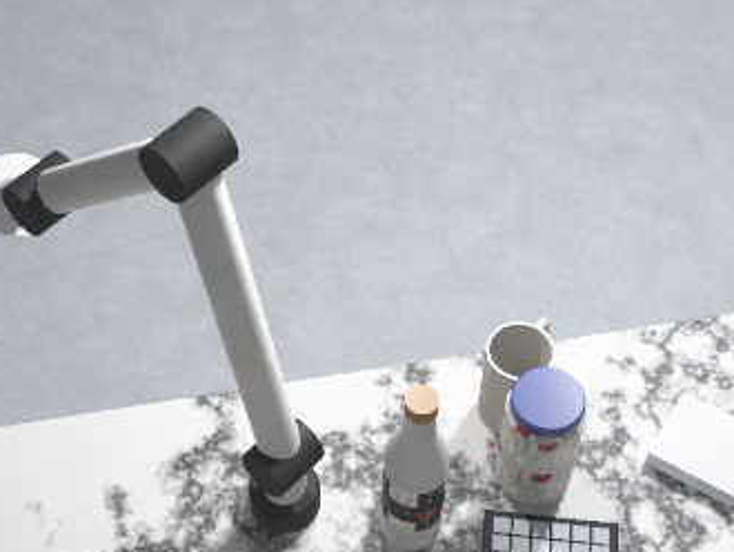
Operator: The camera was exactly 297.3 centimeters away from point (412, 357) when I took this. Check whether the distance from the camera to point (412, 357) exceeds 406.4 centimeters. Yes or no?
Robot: no
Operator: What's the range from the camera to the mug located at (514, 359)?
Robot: 184.7 centimeters
